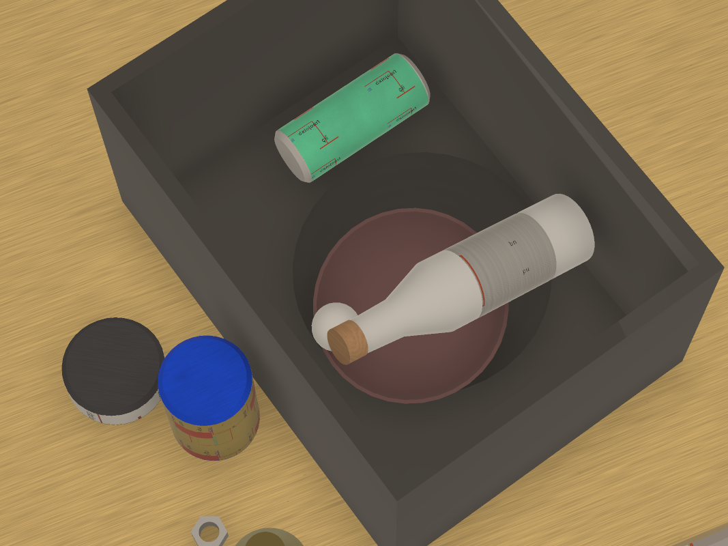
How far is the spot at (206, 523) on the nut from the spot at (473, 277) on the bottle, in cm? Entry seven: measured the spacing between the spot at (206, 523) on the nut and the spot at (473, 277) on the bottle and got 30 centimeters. 30 centimeters.
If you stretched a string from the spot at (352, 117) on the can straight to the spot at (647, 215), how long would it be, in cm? 31 centimeters.
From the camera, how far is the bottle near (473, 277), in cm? 152 centimeters.
